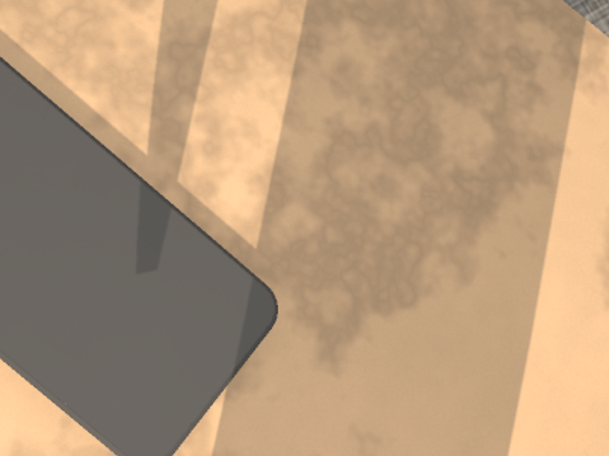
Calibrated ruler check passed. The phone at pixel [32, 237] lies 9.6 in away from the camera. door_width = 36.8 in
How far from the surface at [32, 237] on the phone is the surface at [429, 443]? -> around 6.3 in
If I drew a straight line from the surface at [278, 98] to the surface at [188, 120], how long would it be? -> around 1.5 in
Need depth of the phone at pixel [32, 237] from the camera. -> 9.6 in
